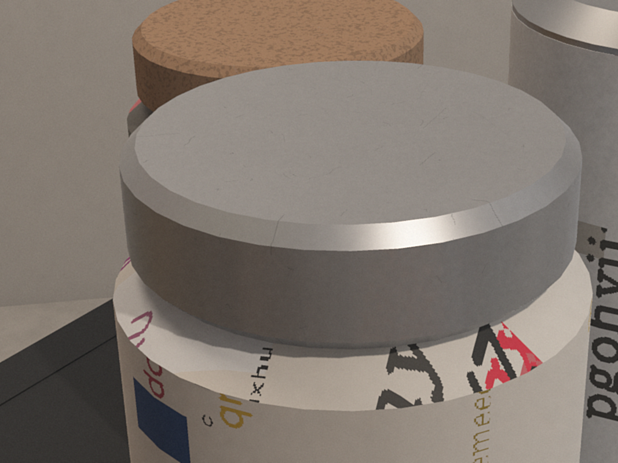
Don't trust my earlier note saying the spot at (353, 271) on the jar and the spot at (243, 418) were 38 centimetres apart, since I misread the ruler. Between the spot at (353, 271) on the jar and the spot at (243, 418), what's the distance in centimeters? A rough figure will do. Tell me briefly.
Somewhere around 2 centimetres.
